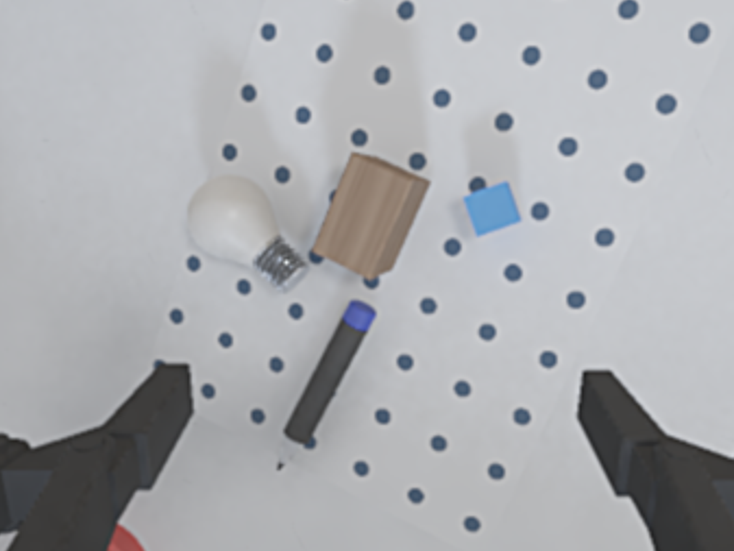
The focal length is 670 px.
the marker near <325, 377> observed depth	418 mm
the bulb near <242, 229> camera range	395 mm
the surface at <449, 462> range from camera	421 mm
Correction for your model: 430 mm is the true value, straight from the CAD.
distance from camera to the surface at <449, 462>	430 mm
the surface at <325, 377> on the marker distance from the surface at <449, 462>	97 mm
